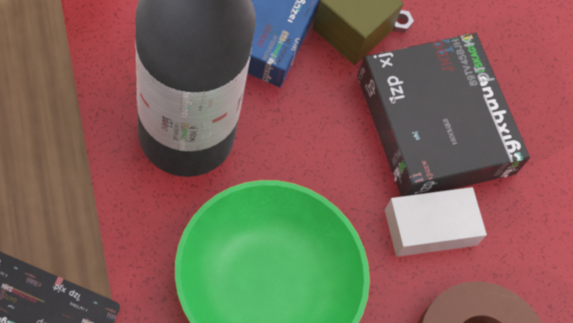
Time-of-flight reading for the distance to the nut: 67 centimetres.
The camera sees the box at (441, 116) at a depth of 61.3 centimetres.
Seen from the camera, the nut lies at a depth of 67 centimetres.
